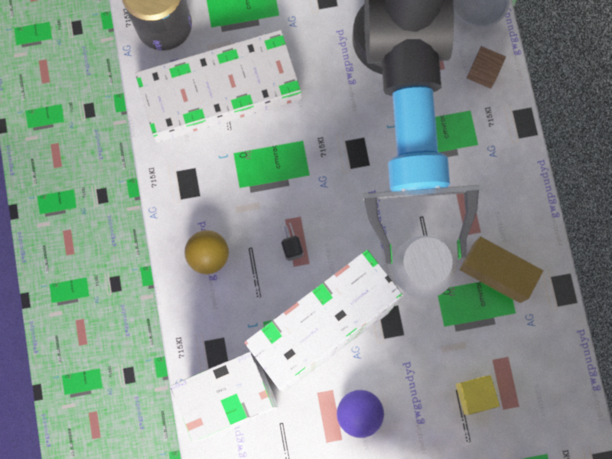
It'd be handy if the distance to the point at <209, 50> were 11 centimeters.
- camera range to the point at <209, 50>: 123 centimeters
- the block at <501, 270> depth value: 116 centimeters
